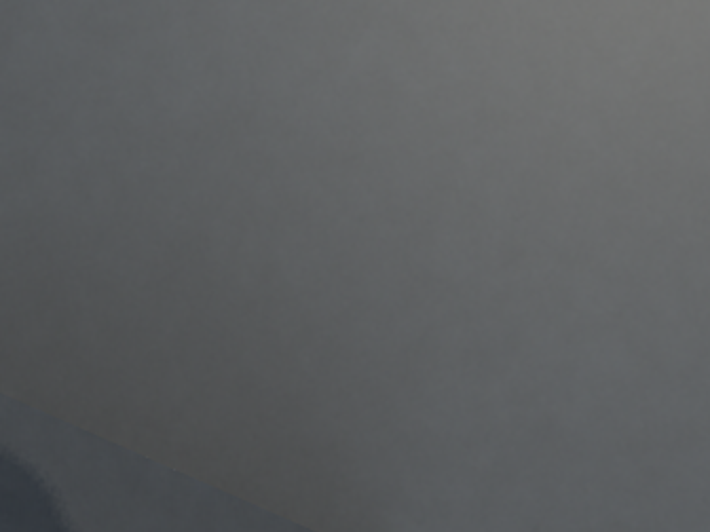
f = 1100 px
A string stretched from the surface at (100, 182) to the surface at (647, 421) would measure 8.2 cm.
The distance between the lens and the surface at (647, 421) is 15.5 cm.
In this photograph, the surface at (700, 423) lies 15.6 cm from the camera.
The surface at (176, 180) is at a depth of 14.7 cm.
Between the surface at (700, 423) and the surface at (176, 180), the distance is 8 cm.
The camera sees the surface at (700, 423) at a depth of 15.6 cm.
